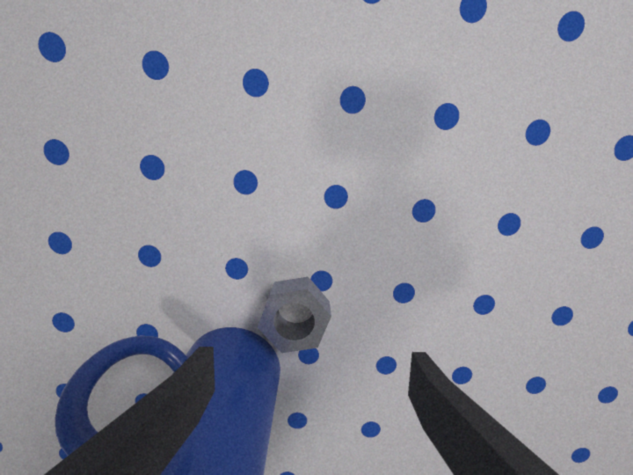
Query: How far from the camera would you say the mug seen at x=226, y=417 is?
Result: About 126 millimeters
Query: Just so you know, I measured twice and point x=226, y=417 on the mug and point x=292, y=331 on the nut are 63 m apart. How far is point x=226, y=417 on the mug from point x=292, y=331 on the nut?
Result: That 63 m doesn't fit this picture. I'd estimate 63 millimeters.
